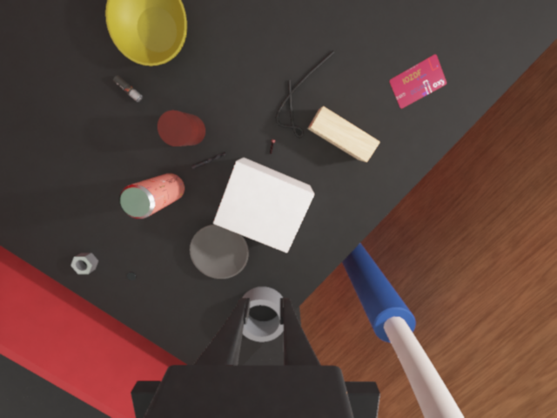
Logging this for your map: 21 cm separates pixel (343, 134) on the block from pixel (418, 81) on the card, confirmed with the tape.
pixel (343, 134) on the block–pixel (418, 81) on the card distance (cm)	21
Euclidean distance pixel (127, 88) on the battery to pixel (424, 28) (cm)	63
